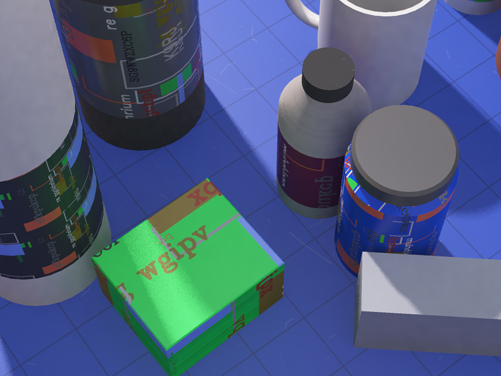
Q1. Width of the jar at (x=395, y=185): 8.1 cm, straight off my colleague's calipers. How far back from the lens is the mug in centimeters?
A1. 84.4 cm

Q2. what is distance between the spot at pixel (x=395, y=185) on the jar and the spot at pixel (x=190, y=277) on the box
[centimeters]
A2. 17.3 cm

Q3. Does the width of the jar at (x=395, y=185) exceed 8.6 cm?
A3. No

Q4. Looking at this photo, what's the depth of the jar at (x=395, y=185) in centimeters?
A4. 72.3 cm

